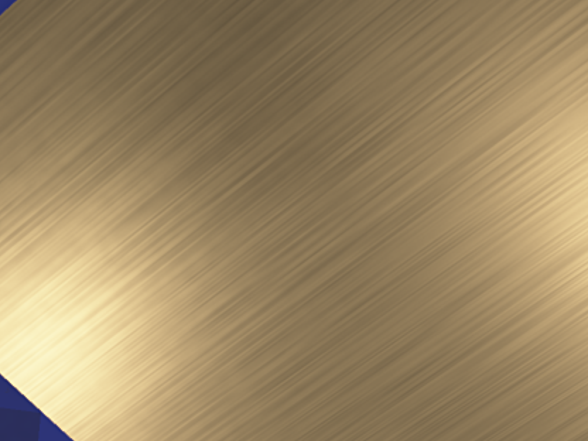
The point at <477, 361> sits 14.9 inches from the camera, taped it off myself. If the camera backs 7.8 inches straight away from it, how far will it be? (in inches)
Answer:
22.7
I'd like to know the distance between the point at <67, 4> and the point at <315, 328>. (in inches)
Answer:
7.7
